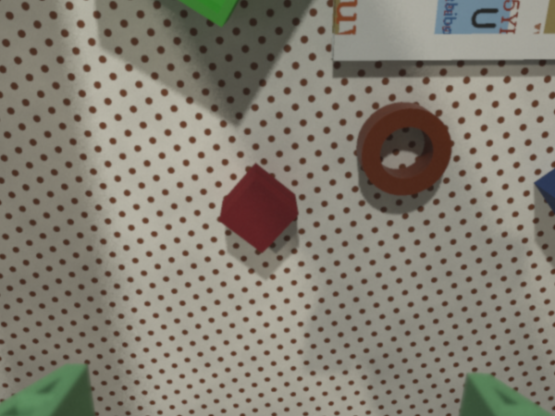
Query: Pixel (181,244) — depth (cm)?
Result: That's 36.3 cm.
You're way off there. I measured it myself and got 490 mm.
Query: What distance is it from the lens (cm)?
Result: I'll go with the given 49 cm.
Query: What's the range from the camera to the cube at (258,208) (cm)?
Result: The depth is 43 cm.
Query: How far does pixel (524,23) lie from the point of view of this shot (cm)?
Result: It's 41.2 cm away.
